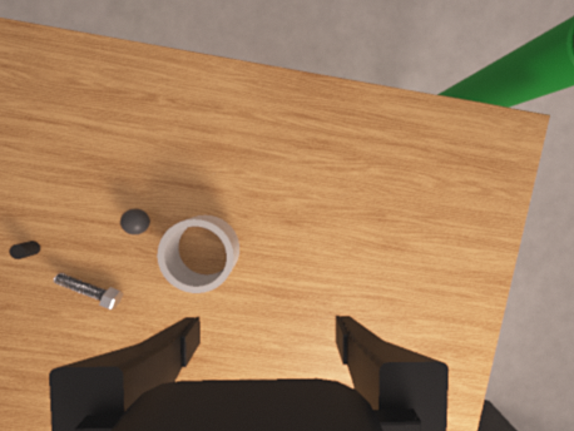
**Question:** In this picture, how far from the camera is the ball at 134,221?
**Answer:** 0.382 metres.

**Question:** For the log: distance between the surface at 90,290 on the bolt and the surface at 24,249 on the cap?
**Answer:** Estimated: 0.094 metres.

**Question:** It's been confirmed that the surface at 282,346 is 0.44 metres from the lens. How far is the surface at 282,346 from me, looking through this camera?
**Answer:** You said it's 0.44 metres.

